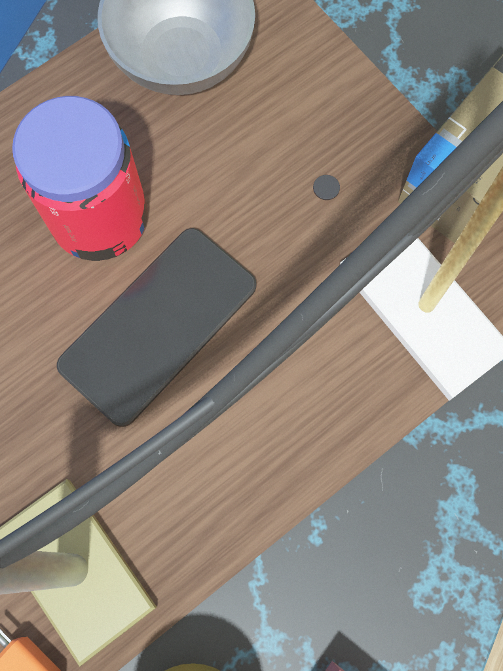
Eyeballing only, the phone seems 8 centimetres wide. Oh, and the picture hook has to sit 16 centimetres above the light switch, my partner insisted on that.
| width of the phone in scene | 7 centimetres. |
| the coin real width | 2 centimetres. |
